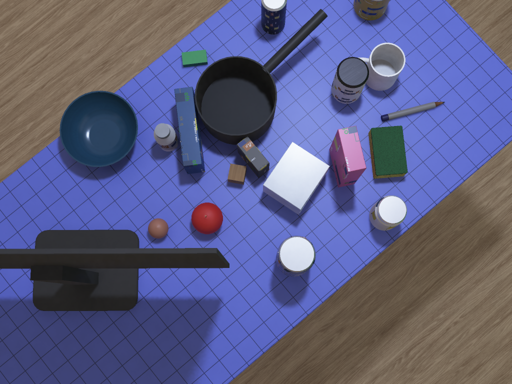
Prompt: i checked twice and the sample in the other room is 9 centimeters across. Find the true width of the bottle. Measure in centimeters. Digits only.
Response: 4

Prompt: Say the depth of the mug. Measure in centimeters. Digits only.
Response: 155

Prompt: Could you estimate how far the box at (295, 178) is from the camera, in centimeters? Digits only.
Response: 143

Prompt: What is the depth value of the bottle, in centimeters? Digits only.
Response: 144

